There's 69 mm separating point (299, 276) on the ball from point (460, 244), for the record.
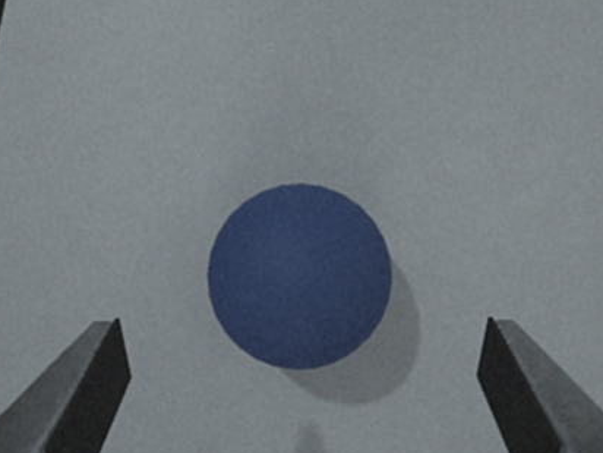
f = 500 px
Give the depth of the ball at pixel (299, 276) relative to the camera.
112 mm
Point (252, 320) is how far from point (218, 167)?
63 mm
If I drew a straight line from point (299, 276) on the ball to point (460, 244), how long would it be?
69 mm
